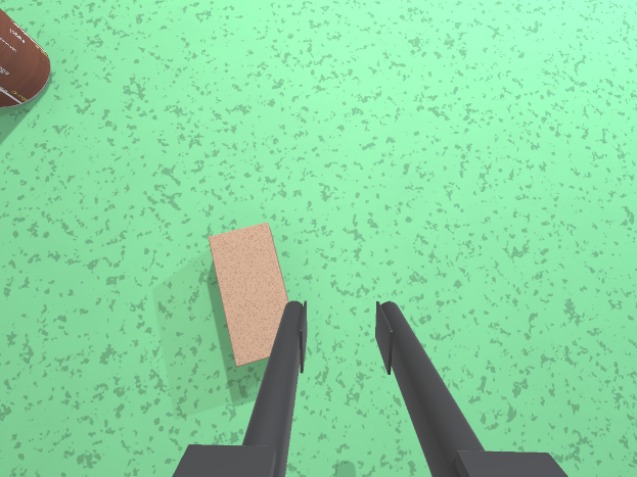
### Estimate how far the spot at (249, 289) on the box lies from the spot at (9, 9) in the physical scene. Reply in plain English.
The direct distance between the spot at (249, 289) on the box and the spot at (9, 9) works out to 367 mm.

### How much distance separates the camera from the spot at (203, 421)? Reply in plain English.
The depth of the spot at (203, 421) is 225 mm.

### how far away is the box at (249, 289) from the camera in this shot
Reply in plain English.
The camera sees the box at (249, 289) at a depth of 216 mm.

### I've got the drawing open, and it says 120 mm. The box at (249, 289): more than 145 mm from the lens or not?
Nope

